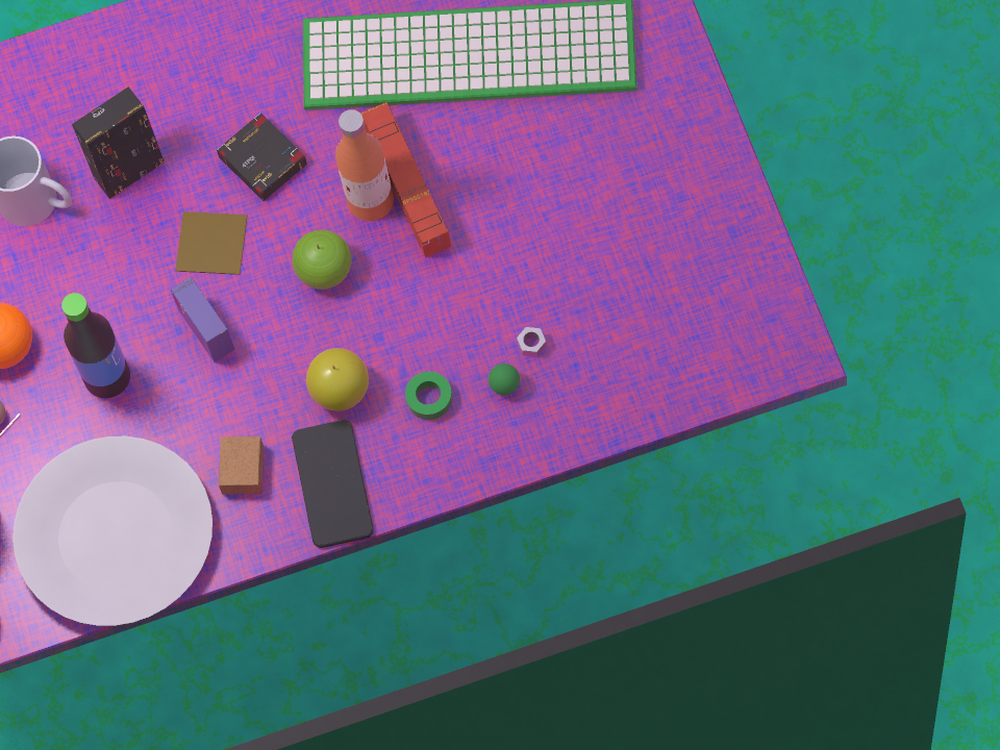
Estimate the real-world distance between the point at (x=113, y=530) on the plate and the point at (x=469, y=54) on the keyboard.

Approximately 2.6 feet.

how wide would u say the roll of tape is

I'd say 0.2 feet.

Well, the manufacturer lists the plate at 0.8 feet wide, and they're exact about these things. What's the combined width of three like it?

That would be 2.4 feet.

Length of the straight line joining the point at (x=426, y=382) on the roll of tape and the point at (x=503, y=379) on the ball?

0.3 feet

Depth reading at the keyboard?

15 feet from the camera.

